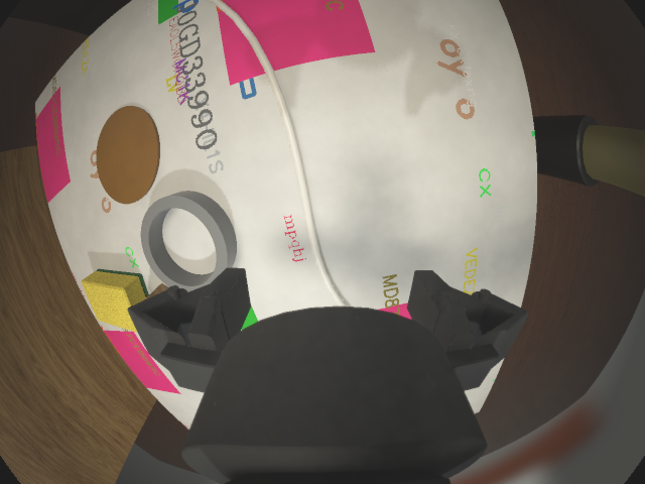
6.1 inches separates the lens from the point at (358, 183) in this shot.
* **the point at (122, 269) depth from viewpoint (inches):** 7.3
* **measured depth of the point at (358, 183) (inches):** 6.1
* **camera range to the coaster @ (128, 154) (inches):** 5.6
